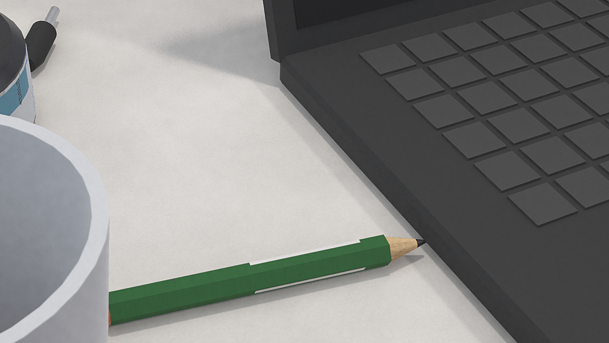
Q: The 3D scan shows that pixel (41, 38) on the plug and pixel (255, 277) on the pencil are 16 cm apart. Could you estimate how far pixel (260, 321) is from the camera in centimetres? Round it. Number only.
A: 33
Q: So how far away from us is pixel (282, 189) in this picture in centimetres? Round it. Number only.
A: 38
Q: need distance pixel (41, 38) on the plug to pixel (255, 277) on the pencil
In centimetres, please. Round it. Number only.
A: 16
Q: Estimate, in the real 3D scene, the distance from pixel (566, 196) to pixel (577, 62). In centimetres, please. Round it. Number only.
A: 8
